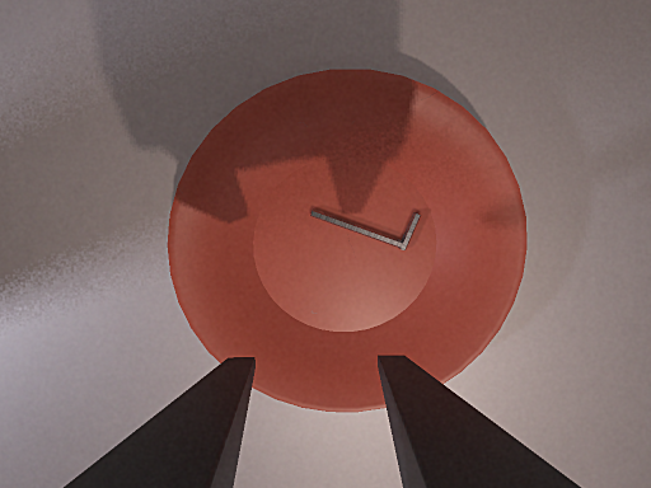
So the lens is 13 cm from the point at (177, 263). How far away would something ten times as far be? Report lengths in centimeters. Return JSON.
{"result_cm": 130}
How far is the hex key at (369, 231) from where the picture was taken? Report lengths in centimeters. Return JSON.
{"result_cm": 14}
